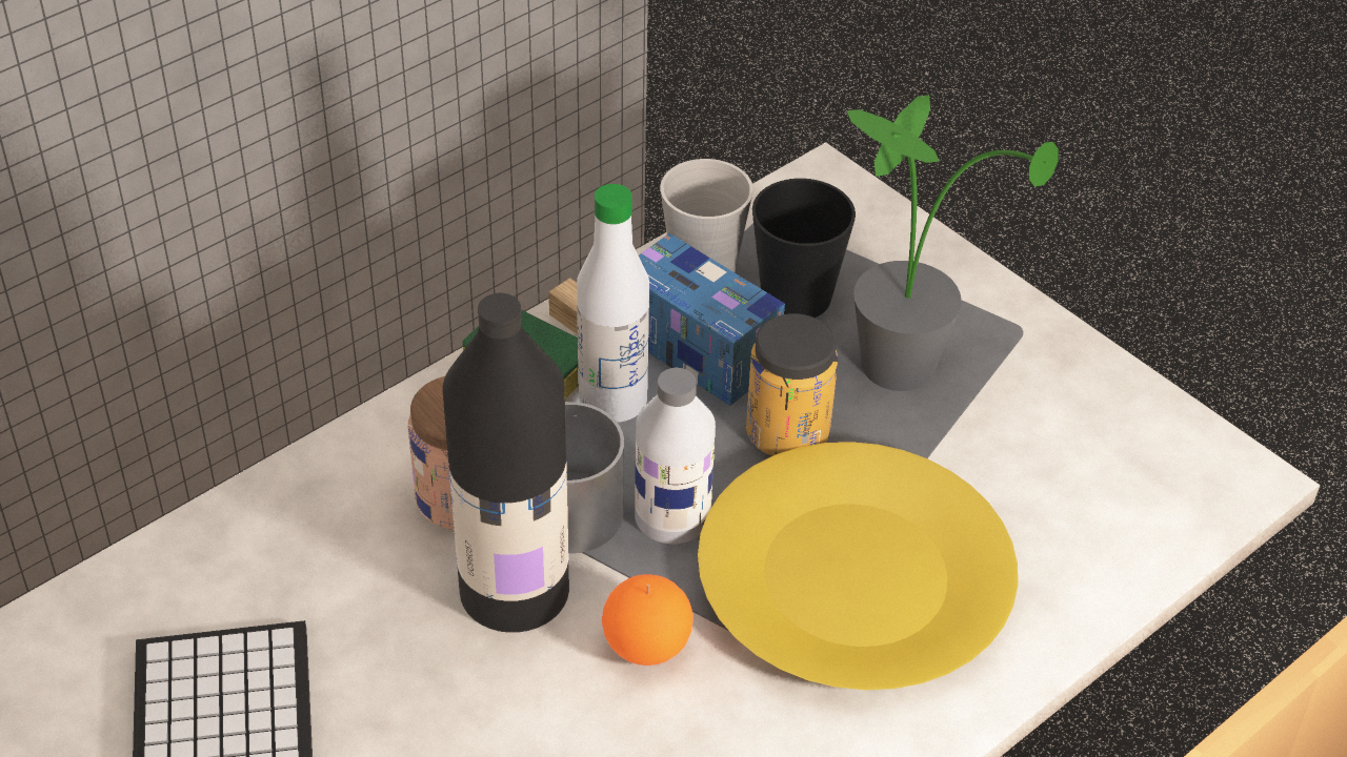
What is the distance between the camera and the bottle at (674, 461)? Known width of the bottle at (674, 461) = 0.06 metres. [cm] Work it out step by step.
Real span = 6.0 cm (your figure)
Opposite edges: (636, 455), (713, 456)
Span in the image = √((713 − 636)² + (456 − 455)²) = 77 px
Focal length ≈ 2050 px
Depth = focal length × real span / span in the image = 2050 × 6.0 / 77 = 159.7 cm
